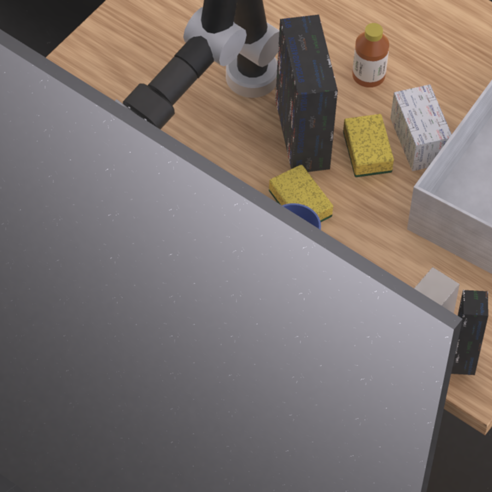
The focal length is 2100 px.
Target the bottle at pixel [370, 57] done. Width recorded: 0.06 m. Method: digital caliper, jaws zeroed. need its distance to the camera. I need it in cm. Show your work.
True span = 6.0 cm, as given
Edge pixels: (354, 53), (387, 57)
Span in pixels = sqrt((387 - 354)^2 + (57 - 53)^2) = 33 px
Depth = focal length * true span / span in pixels = 2100 * 6.0 / 33 = 381.8 cm
